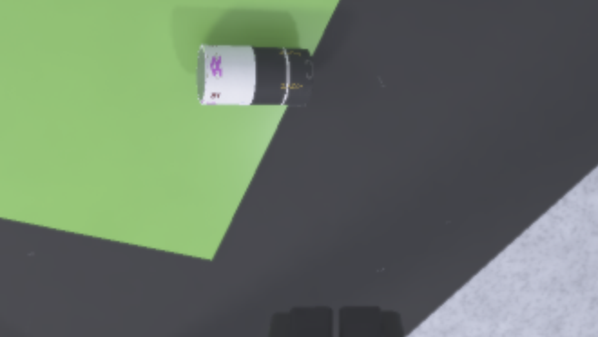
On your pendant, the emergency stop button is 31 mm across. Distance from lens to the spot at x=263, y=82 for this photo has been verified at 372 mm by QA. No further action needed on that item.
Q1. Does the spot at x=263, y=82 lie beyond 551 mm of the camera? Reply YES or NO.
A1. NO

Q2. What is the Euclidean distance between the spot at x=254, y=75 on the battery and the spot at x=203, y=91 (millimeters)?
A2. 23 mm

